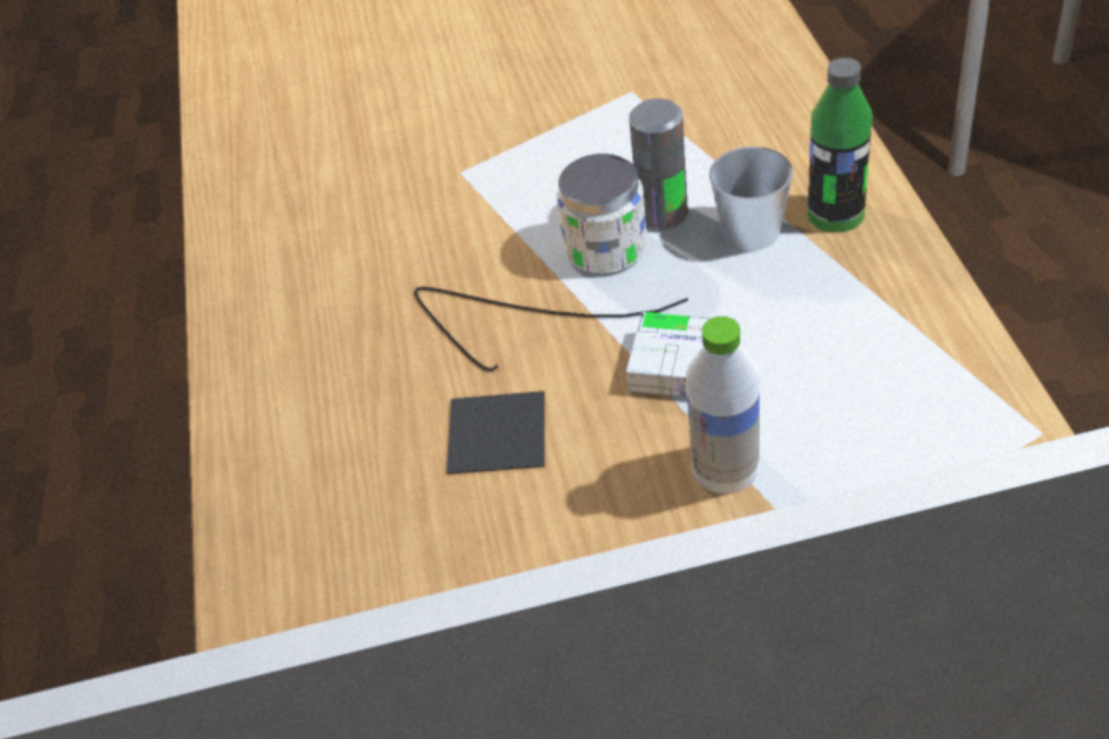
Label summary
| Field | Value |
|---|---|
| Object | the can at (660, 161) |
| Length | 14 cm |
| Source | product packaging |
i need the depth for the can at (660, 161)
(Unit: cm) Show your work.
Real span = 14.0 cm (from the question)
Endpoints: (654, 99), (665, 228)
Apparent span = √((665 − 654)² + (228 − 99)²) = 129 px
Focal length ≈ 1300 px
Depth = focal length × real span / apparent span = 1300 × 14.0 / 129 = 141.1 cm
